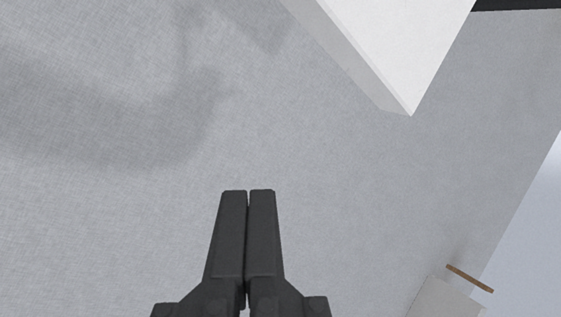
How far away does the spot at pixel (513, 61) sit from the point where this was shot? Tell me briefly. 210.3 centimeters or so.
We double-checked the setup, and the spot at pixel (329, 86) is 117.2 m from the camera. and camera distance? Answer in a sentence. About 117.2 centimeters, going by the photo. Is 117.2 m a typo?
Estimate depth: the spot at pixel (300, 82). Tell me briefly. Estimated at 108.7 centimeters.
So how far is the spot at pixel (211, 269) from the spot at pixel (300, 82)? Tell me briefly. Approximately 103.4 centimeters.
